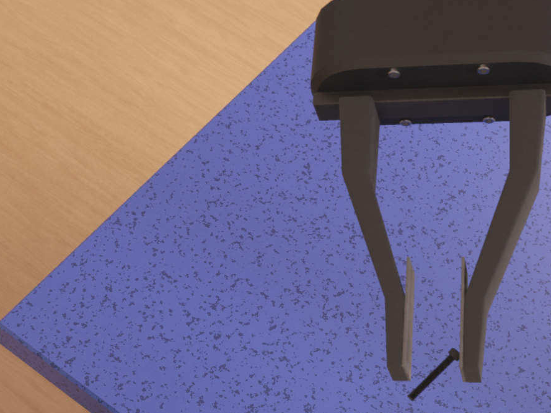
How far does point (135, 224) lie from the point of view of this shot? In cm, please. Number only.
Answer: 75.9
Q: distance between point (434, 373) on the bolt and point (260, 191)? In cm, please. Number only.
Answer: 40.9
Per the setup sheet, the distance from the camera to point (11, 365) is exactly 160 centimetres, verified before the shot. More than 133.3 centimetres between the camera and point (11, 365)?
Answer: yes
